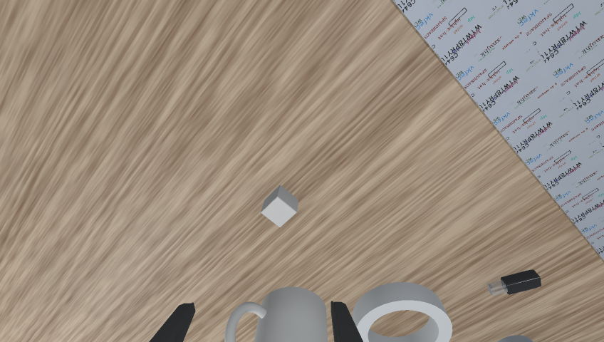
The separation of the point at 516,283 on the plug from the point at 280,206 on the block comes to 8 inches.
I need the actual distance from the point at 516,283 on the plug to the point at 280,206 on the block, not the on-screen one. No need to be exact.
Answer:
8 inches
